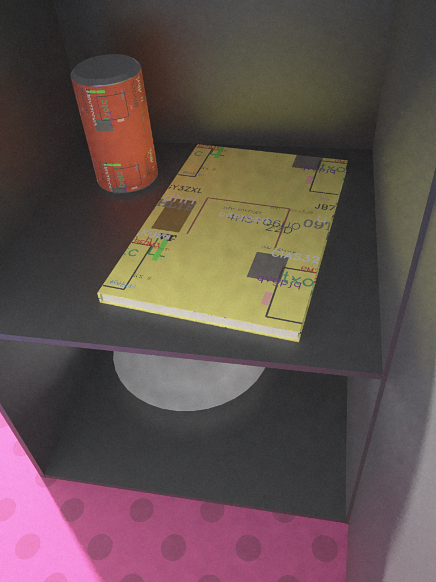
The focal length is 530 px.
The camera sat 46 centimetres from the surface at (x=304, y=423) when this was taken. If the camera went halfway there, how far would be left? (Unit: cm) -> 23 centimetres
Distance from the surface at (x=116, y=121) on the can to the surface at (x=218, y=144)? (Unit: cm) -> 11.3 centimetres
